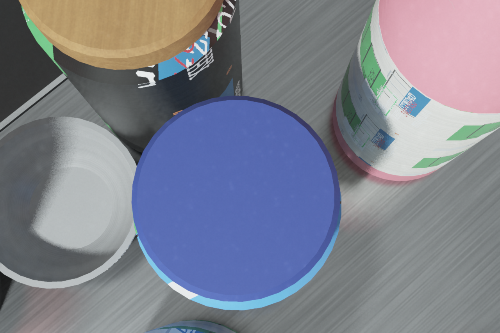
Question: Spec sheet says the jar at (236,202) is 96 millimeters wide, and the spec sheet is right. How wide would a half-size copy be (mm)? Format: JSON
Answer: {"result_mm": 48}

